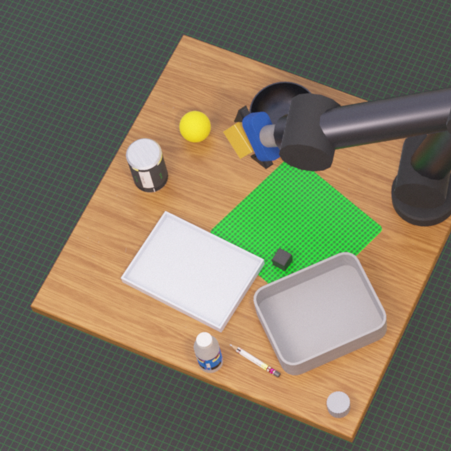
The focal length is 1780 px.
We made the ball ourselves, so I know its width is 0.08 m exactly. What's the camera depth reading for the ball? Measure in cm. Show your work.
Actual size = 8.0 cm (from the question)
Edges: (179, 126), (210, 126)
Apparent size = 210 − 179 = 31 px
Distance from the camera = focal length × actual size / apparent size = 1780 × 8.0 / 31 = 459.4 cm
